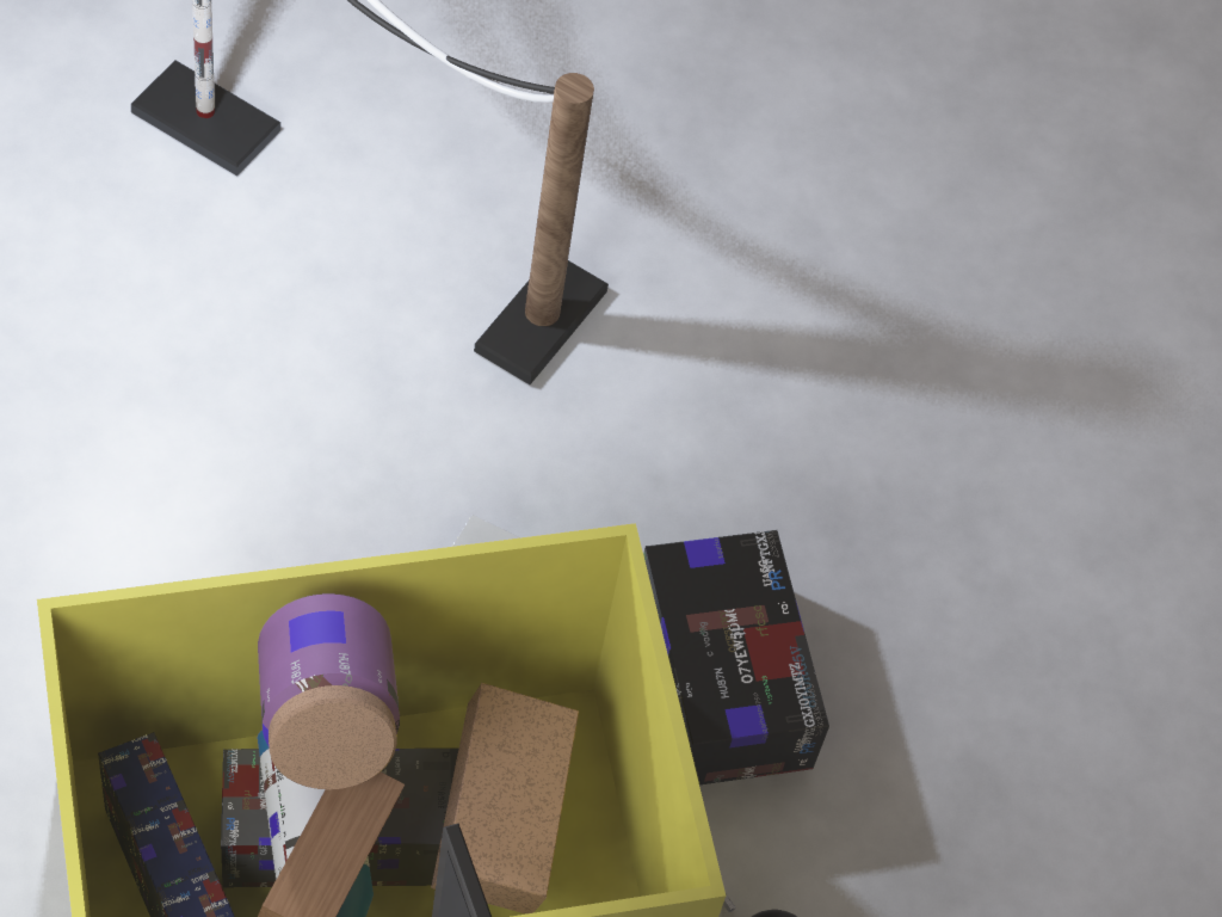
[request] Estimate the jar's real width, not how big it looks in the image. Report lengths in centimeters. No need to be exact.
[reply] 8
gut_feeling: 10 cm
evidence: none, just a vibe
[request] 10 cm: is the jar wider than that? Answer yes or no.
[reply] No
